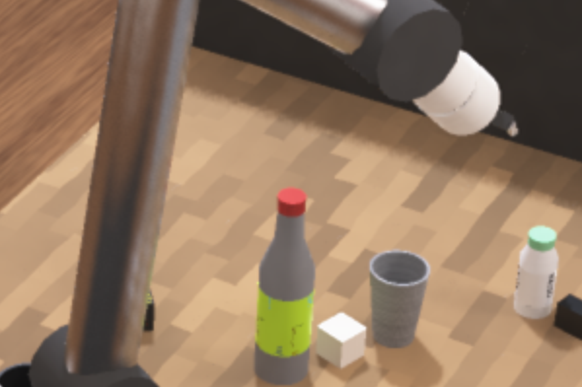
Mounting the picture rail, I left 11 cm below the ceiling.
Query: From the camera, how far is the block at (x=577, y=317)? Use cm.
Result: Around 271 cm.
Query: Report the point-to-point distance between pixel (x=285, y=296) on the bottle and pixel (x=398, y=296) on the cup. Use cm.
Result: About 15 cm.
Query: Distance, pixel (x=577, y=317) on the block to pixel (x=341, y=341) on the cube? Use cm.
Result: Roughly 27 cm.
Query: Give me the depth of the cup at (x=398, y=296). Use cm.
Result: 266 cm, roughly.
